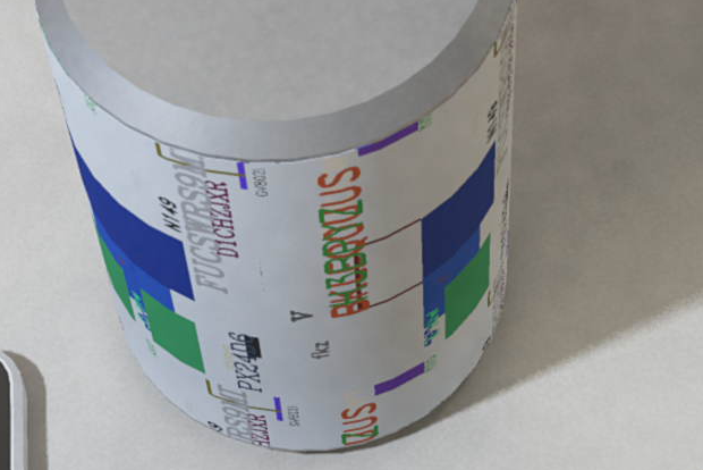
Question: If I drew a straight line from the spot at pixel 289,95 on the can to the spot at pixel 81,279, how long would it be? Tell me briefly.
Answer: They're about 124 mm apart.

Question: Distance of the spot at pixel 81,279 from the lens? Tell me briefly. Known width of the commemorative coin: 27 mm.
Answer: Approximately 447 mm.

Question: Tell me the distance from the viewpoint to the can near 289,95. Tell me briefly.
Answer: 335 mm or so.

